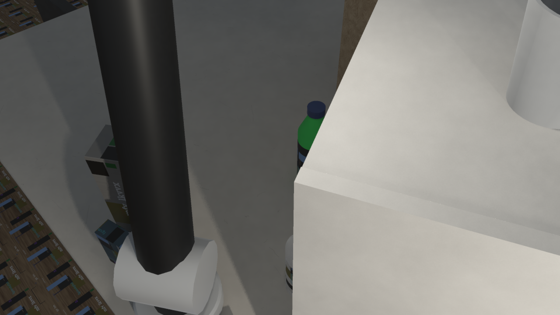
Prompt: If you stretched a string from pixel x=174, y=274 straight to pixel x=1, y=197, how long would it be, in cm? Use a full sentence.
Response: The straight-line distance between pixel x=174, y=274 and pixel x=1, y=197 is 183.6 cm.

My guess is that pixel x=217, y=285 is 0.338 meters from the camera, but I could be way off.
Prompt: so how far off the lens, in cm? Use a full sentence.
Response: Pixel x=217, y=285 sits 68 cm from the camera.

